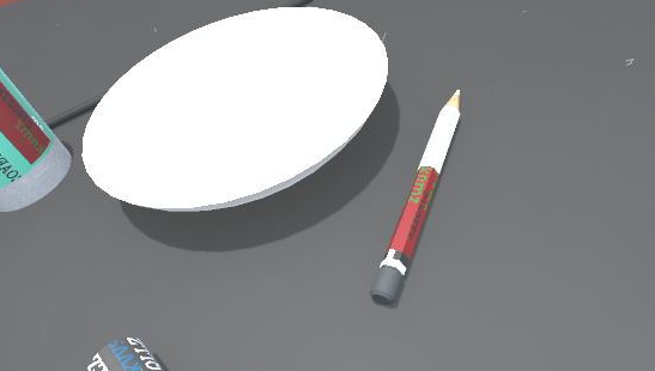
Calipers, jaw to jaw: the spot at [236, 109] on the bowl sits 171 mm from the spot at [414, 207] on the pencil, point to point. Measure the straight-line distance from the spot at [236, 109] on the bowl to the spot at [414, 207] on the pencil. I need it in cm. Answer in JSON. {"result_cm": 17.1}
